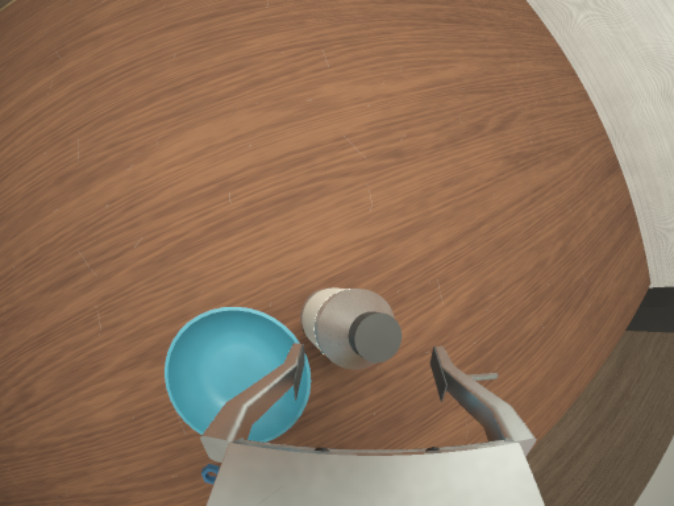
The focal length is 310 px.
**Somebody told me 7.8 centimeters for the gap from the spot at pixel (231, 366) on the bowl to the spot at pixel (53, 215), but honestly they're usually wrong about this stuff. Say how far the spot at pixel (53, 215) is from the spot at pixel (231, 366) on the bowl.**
~25.1 centimeters.

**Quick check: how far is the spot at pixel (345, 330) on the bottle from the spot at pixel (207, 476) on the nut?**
~23.2 centimeters.

